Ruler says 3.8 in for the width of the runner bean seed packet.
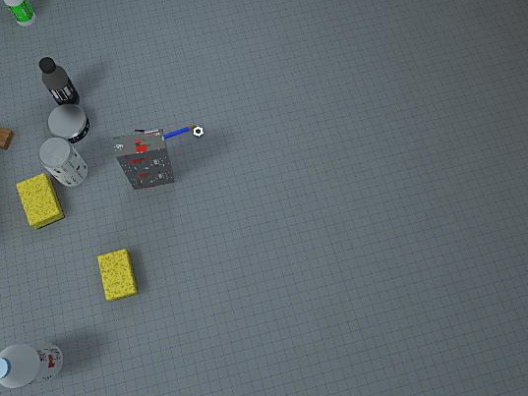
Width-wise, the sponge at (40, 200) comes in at 2.7 in.
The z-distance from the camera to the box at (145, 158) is 33.3 in.
